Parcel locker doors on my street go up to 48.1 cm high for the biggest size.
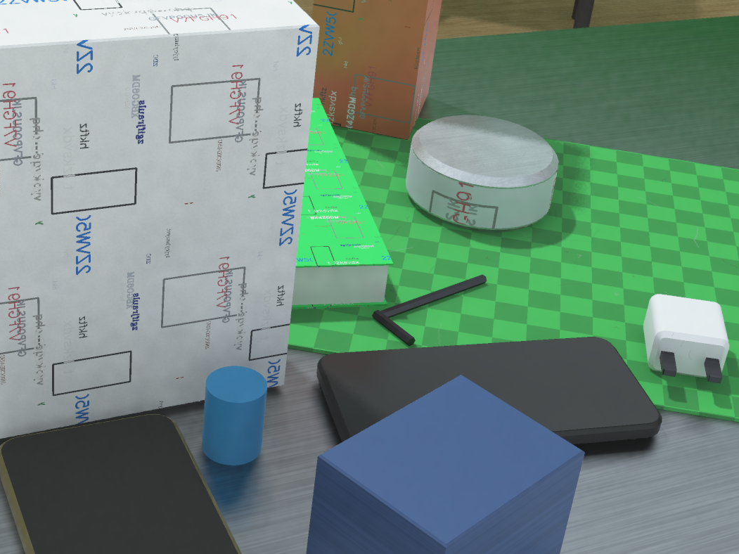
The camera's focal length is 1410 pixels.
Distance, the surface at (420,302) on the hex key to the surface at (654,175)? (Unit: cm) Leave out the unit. 23.4
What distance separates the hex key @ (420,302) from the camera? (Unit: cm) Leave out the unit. 71.5
